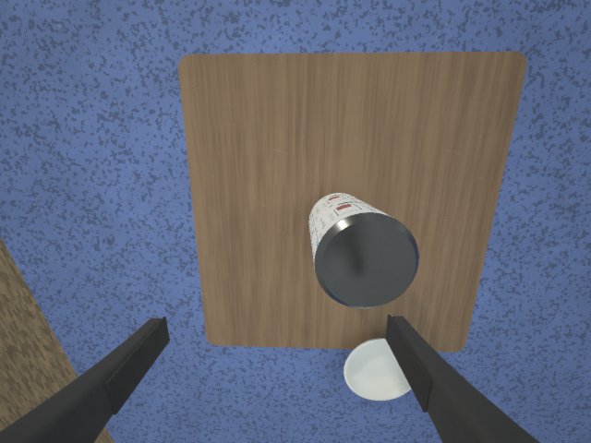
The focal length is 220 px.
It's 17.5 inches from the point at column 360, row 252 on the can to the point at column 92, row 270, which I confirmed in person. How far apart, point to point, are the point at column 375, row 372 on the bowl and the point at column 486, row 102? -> 18 inches
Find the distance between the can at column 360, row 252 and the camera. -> 7 inches
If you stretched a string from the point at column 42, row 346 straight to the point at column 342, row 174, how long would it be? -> 97.2 inches
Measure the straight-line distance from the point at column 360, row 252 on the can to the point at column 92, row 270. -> 17.5 inches
